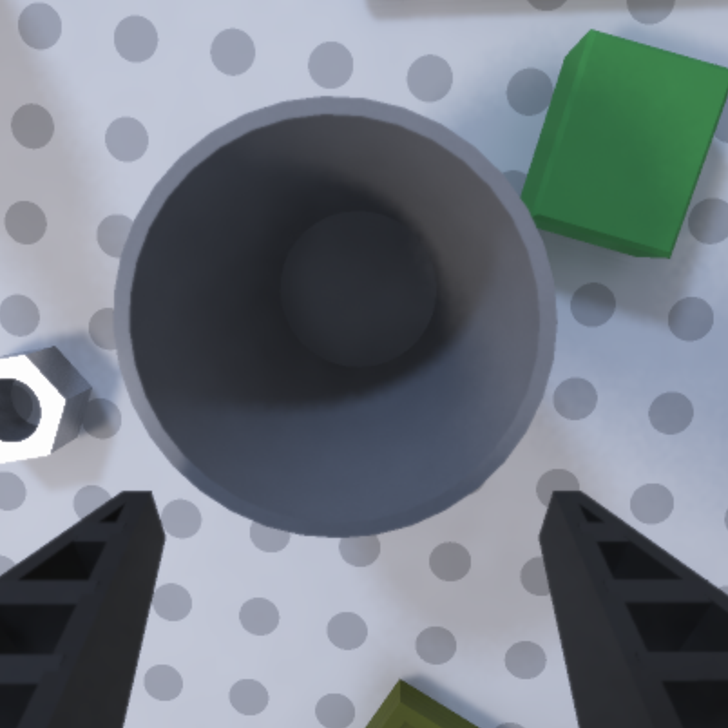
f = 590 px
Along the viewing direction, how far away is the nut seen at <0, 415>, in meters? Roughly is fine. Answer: Around 0.2 metres.
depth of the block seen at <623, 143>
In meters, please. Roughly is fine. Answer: The depth is 0.15 metres.
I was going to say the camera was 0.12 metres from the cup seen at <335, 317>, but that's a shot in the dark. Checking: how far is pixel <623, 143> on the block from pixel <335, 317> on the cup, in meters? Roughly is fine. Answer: Around 0.1 metres.
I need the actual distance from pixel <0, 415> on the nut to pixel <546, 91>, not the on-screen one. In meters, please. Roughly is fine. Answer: Looks like 0.2 metres.
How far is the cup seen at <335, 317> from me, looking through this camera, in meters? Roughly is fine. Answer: Its depth is about 0.19 metres.
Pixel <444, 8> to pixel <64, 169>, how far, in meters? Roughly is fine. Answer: They're about 0.13 metres apart.
